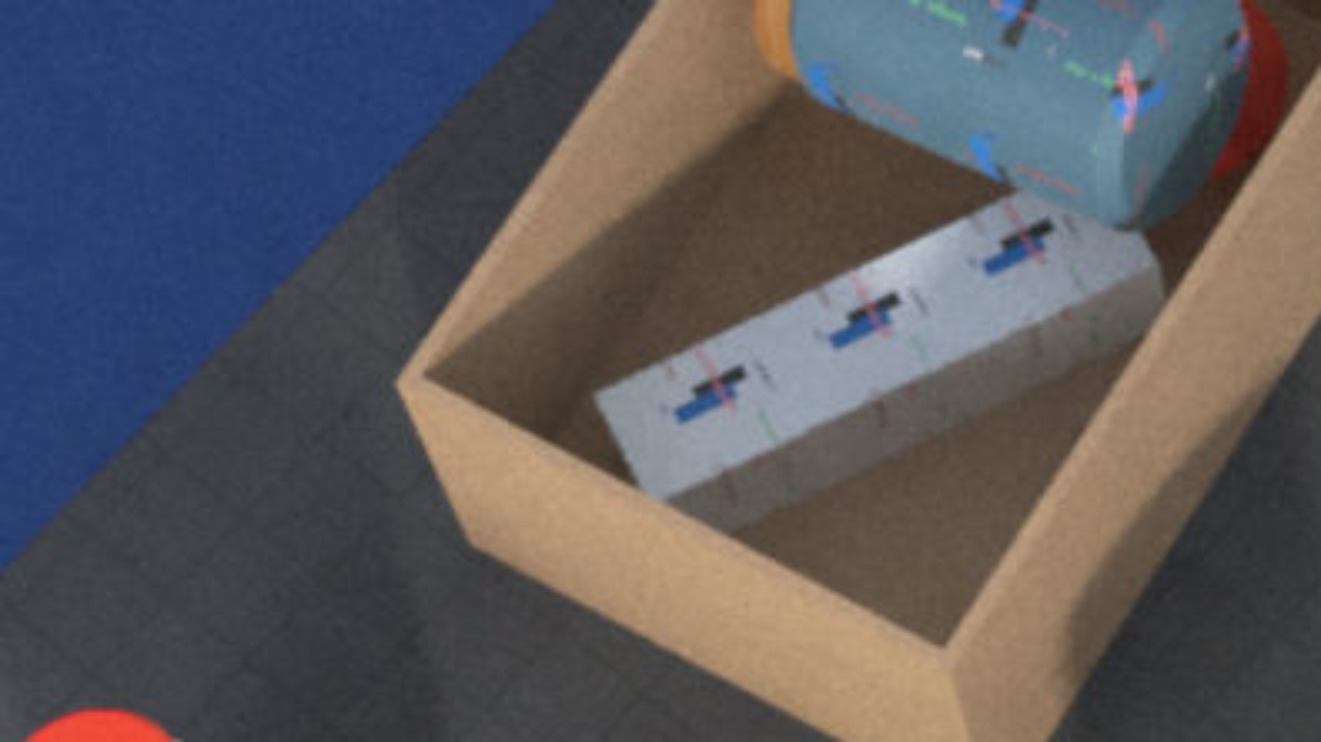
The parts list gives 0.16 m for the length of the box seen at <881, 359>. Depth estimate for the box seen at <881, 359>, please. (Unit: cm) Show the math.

Real span = 16.0 cm (as stated)
Opposite edges: (629, 479), (1142, 234)
Span in pixels = √((1142 - 629)² + (479 - 234)²) = 569 px
Focal length ≈ 6310 px
Distance = focal length · real span / span in pixels = 6310 · 16.0 / 569 = 177.4 cm
